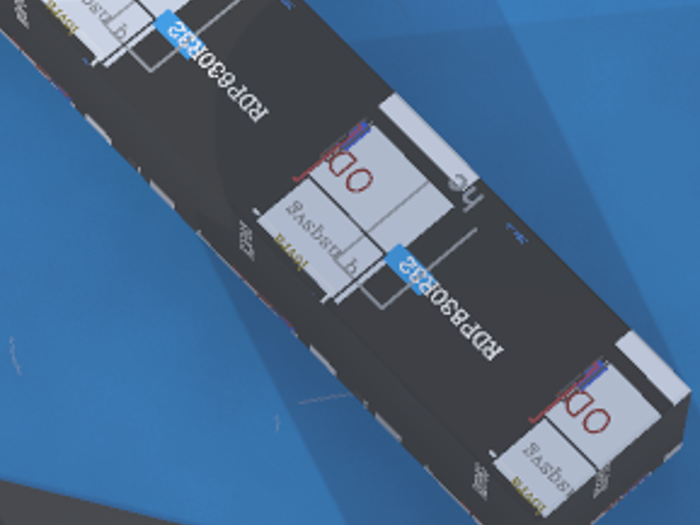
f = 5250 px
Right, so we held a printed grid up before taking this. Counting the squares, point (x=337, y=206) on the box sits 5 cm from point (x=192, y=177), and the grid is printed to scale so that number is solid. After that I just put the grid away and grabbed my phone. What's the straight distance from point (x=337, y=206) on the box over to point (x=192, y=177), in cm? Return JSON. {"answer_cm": 5}
